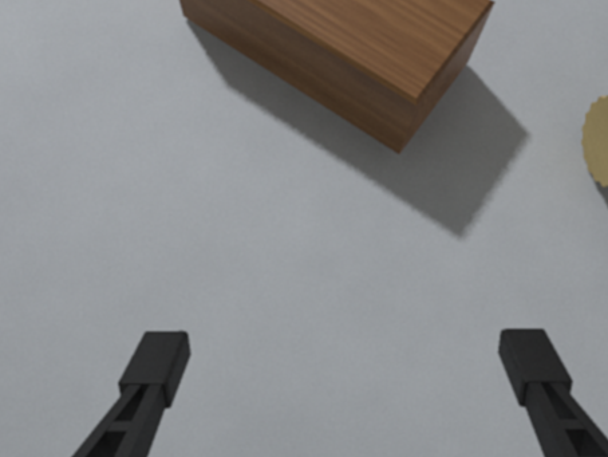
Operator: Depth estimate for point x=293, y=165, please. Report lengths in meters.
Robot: 0.194 m.
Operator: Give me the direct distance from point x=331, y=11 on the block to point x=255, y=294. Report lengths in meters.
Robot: 0.086 m.
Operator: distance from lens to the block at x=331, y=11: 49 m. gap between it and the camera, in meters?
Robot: 49 m can't be right. It looks like about 0.175 m.
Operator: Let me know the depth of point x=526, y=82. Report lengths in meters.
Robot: 0.206 m.
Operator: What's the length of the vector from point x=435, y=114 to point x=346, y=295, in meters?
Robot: 0.071 m.
